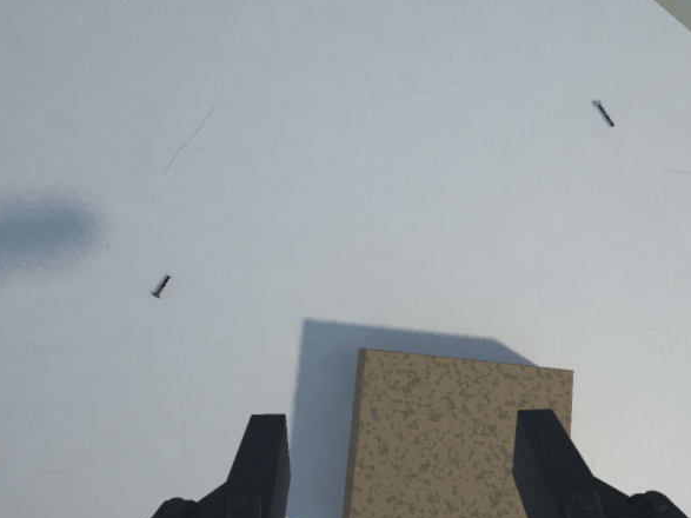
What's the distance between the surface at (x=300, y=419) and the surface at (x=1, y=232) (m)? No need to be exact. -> 0.26
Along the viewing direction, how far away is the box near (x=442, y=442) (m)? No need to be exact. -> 0.39
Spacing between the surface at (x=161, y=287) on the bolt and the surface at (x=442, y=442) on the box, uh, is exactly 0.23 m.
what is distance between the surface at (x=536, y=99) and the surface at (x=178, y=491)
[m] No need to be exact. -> 0.41
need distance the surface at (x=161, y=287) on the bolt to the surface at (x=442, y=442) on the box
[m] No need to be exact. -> 0.23
